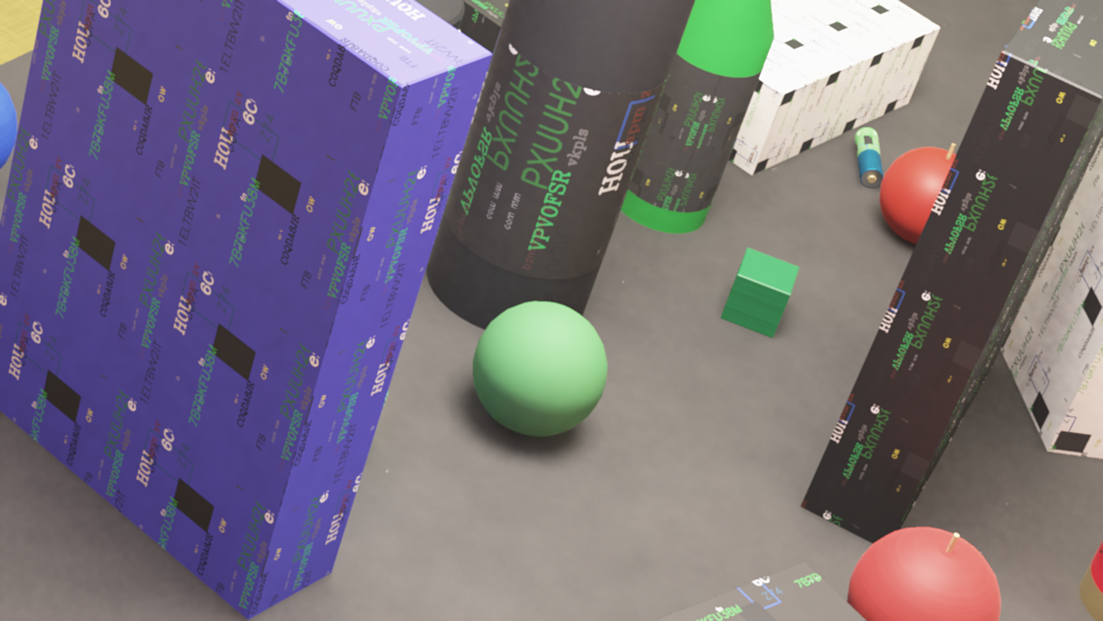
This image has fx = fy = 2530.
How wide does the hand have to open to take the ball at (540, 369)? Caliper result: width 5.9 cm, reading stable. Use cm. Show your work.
True size: about 5.9 cm (from the question)
No estimate is needed, so the answer is 5.9 cm.
